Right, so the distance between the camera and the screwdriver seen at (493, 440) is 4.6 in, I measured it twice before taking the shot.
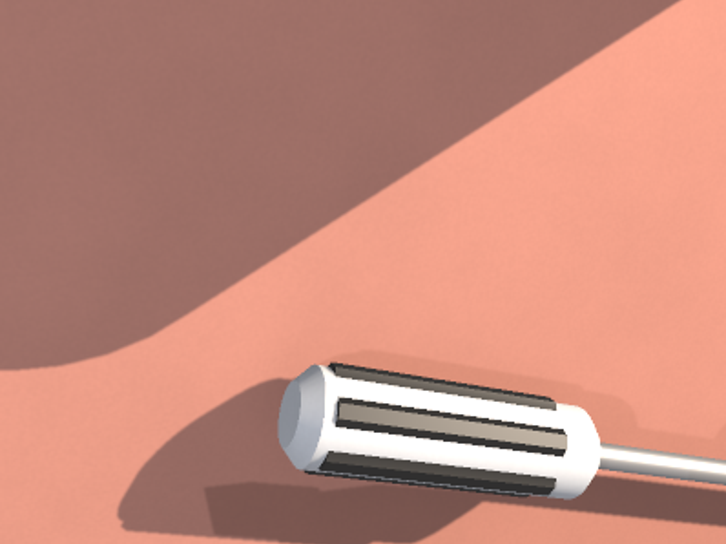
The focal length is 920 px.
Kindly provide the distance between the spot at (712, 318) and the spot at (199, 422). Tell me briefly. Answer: 3 in
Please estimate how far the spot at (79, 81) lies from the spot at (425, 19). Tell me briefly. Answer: I get 1.6 in.
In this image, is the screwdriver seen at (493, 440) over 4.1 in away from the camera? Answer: Yes.
